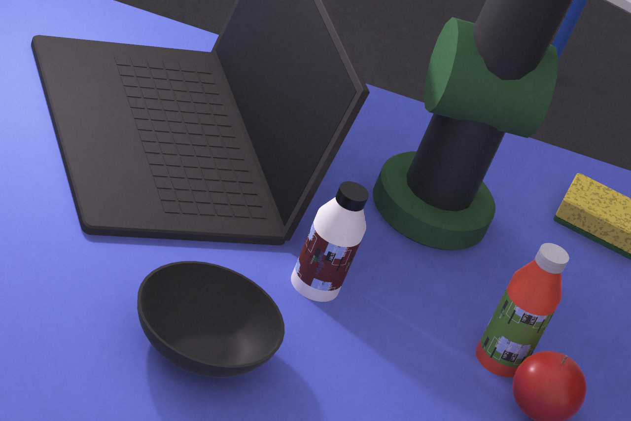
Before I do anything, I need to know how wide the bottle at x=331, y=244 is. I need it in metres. Around 0.05 metres.
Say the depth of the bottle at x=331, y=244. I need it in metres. Around 1.81 metres.
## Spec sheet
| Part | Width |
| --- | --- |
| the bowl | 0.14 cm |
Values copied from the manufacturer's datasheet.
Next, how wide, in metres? It looks closer to 0.14 metres, so I'd double-check that 0.14 cm.
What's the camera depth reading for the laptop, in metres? Around 2.01 metres.
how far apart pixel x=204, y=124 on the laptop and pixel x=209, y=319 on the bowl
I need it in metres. Around 0.3 metres.
